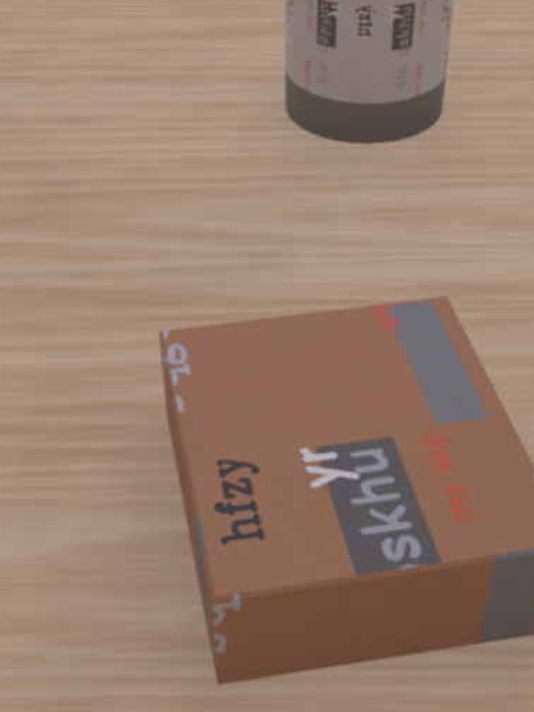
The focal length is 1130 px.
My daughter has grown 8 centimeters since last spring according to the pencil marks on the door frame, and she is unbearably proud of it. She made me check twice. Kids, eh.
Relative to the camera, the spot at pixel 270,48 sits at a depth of 47 centimeters.
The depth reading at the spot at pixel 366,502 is 23 centimeters.
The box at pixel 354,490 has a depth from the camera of 23 centimeters.
